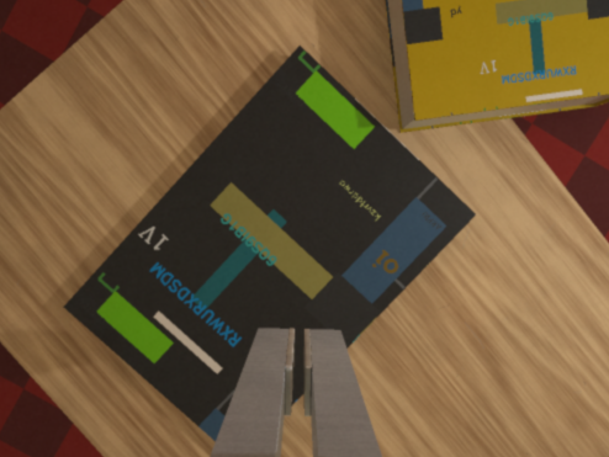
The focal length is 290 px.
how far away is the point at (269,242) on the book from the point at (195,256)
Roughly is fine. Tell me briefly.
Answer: Roughly 0.05 m in a straight line.
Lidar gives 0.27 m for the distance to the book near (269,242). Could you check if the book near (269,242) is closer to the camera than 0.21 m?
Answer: No
